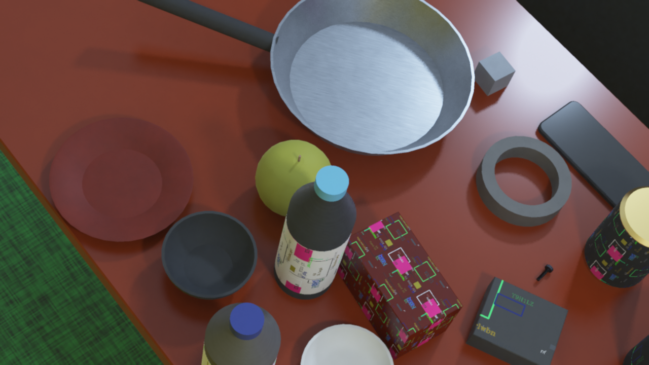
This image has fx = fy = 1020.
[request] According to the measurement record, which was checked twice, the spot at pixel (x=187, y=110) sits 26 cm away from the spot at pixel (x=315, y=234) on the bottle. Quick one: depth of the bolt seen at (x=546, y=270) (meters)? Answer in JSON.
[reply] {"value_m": 0.998}
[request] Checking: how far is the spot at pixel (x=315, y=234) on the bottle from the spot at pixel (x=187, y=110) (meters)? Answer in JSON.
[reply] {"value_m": 0.26}
